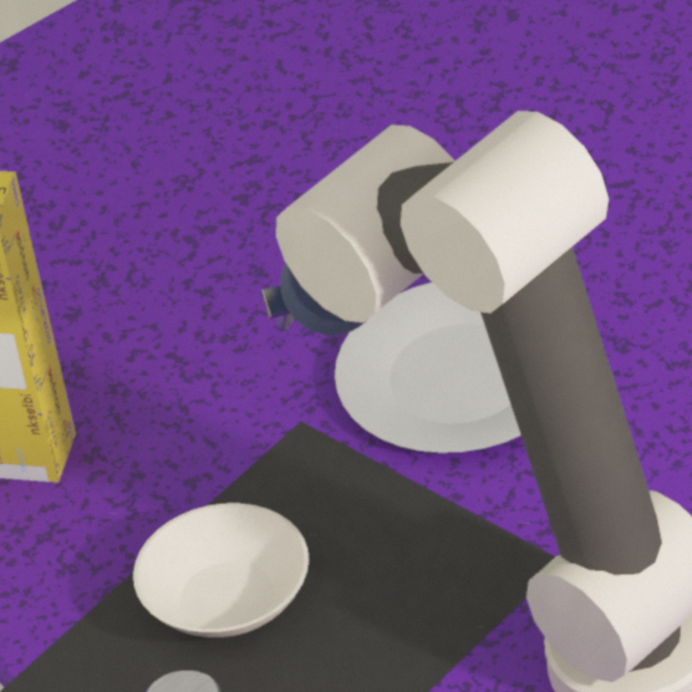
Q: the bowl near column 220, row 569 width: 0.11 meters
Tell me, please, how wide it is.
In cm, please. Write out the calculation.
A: True size = 11.0 cm (your figure)
No estimate is needed, so the answer is 11.0 cm.
